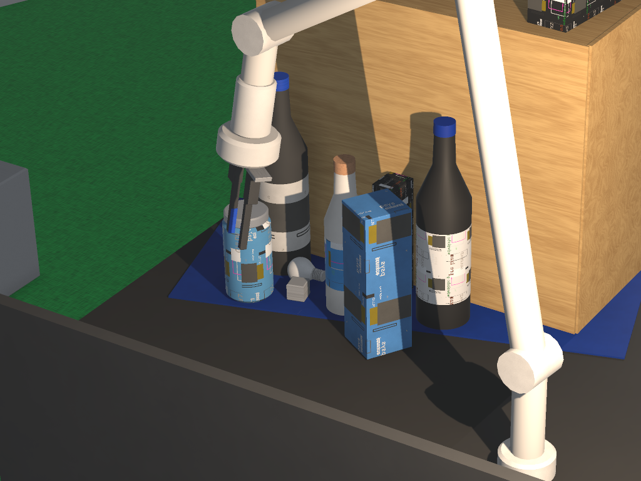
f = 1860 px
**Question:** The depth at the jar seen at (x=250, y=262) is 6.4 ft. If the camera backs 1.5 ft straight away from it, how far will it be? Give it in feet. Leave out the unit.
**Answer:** 7.9

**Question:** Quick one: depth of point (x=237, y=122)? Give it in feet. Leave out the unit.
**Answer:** 5.8

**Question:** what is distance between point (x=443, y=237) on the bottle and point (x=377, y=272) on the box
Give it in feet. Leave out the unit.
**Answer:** 0.3

